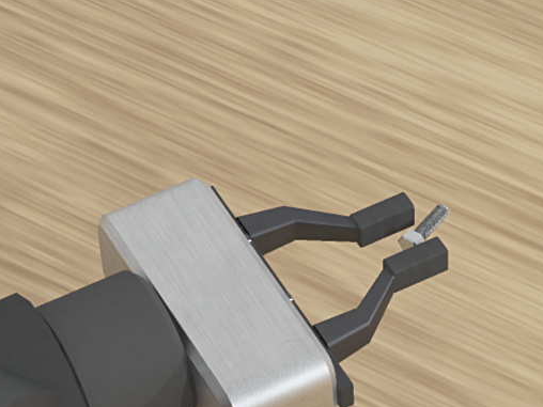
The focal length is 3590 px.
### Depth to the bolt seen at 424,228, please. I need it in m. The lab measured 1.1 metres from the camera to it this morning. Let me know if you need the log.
I'll go with the given 1.1 metres.

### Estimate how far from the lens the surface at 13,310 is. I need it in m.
The depth is 1 metre.

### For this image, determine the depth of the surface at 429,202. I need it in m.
The depth is 1.2 metres.

